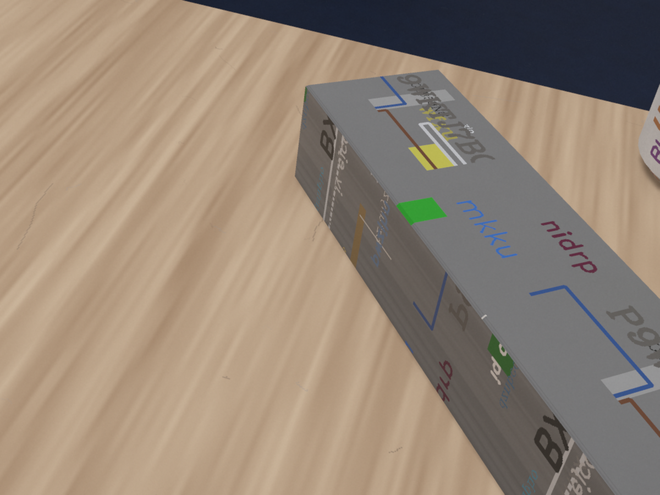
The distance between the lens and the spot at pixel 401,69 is 391 mm.
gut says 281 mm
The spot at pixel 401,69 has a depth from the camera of 391 mm.
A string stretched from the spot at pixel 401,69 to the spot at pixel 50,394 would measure 213 mm.
